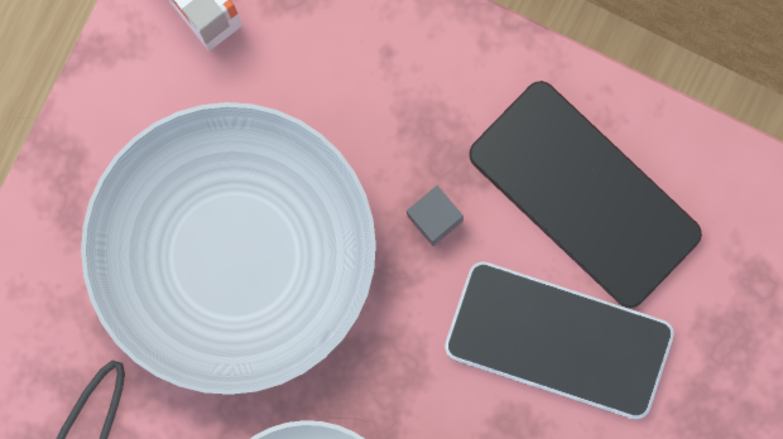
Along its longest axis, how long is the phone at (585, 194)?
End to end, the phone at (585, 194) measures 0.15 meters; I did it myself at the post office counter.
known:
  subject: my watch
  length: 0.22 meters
0.15 meters
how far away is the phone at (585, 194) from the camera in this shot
1.64 meters
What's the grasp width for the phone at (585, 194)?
0.07 meters
